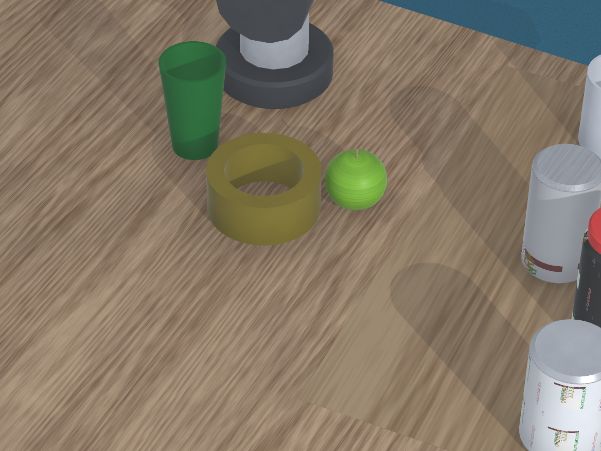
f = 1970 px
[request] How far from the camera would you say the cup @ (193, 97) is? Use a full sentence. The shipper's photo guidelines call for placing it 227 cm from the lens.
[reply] The distance between the lens and the cup @ (193, 97) is 191 cm.
